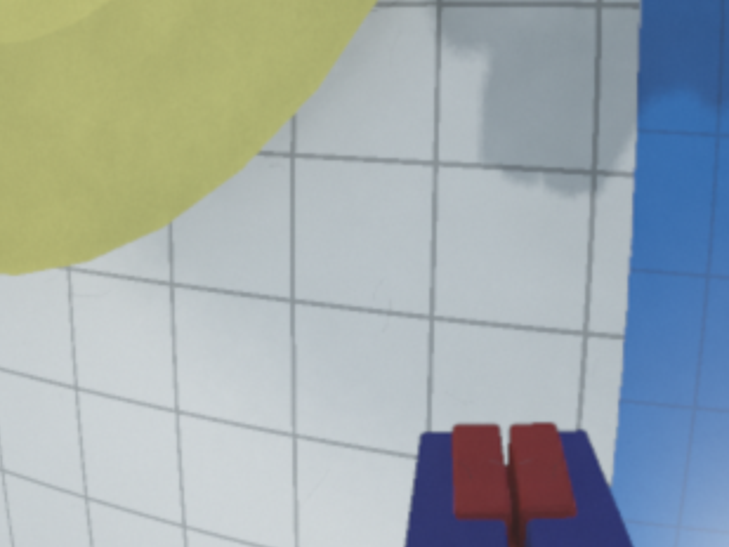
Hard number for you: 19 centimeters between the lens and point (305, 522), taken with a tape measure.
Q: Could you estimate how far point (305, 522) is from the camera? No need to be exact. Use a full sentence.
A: The camera sees point (305, 522) at a depth of 19 centimeters.
